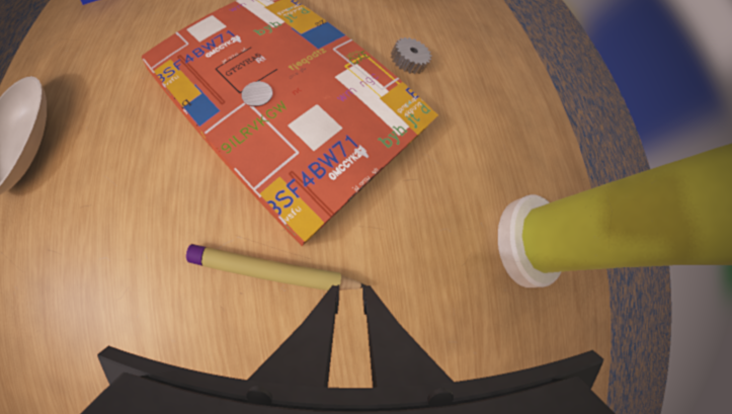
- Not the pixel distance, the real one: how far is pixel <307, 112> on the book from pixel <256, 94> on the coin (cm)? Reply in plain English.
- A straight line from pixel <307, 112> on the book to pixel <256, 94> on the coin would be 4 cm long.
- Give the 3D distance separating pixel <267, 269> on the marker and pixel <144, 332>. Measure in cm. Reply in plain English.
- The straight-line distance between pixel <267, 269> on the marker and pixel <144, 332> is 11 cm.
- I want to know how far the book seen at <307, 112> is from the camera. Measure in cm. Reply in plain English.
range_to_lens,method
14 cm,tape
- The distance between the lens and the book seen at <307, 112> is 14 cm.
